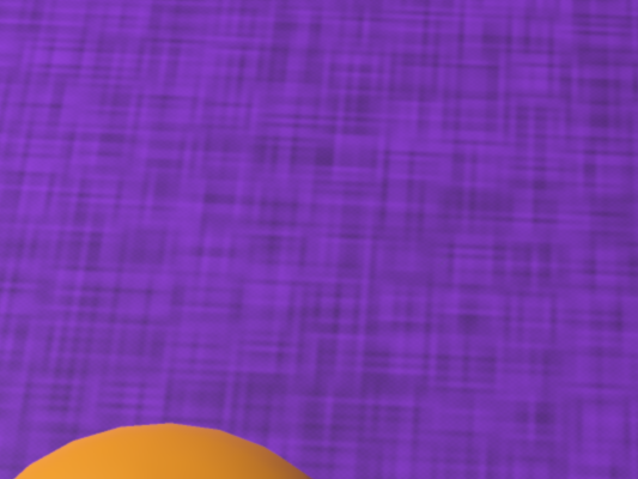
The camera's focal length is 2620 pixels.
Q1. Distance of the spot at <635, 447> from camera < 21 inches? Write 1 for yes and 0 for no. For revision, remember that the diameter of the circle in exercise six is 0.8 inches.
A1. 1

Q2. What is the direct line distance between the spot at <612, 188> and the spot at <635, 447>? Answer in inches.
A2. Roughly 2.2 inches.

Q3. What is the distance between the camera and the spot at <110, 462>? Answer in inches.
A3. That's 13.8 inches.

